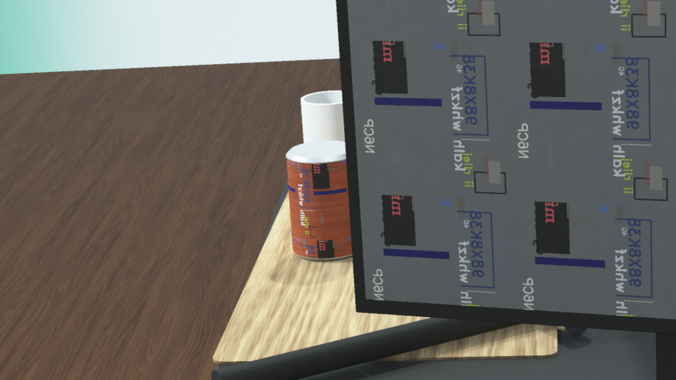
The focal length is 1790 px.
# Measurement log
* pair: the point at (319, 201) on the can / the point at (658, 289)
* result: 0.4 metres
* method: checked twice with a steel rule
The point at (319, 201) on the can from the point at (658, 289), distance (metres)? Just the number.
0.4
